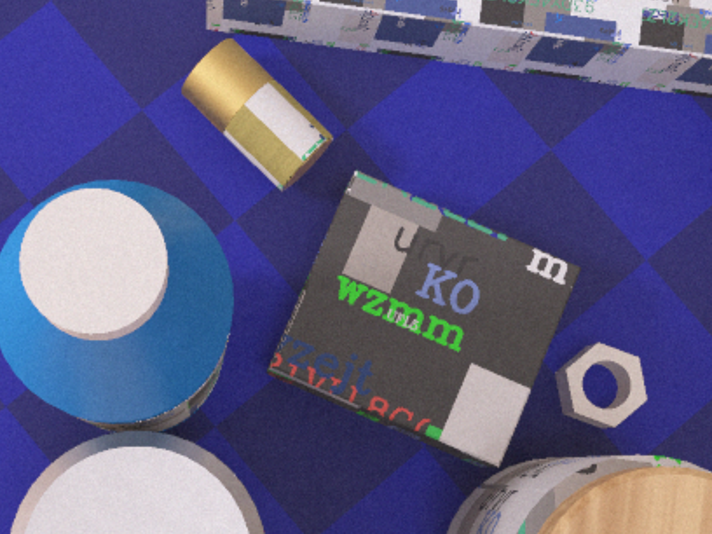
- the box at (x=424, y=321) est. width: 8.2 cm
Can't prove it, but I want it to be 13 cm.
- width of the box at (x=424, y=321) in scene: 8.2 cm
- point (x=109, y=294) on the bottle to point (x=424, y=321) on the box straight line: 18.3 cm
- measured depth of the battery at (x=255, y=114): 41.6 cm
